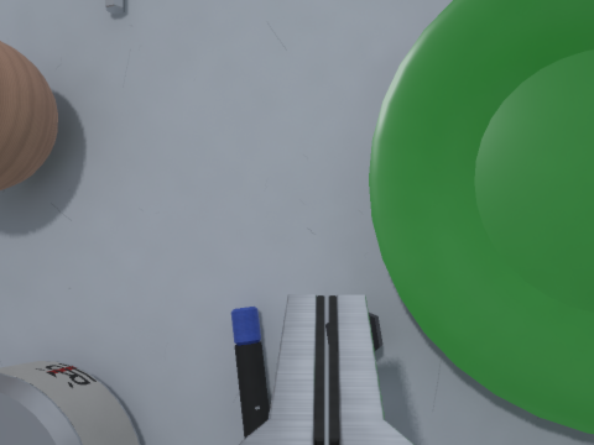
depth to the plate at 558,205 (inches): 6.3
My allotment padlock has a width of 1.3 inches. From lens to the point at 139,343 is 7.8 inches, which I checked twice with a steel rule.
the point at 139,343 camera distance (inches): 7.8
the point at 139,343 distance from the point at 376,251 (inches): 3.7
